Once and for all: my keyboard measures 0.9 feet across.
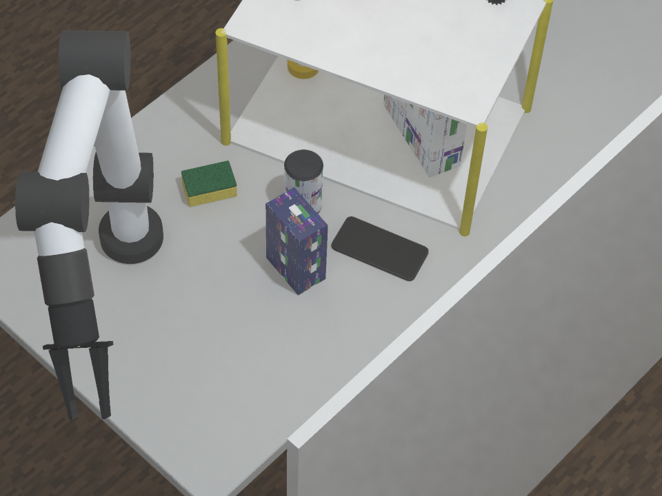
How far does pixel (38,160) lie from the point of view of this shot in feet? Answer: 12.1 feet
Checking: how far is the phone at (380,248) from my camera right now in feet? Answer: 9.1 feet
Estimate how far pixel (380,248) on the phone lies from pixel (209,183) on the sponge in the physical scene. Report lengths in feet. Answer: 1 foot
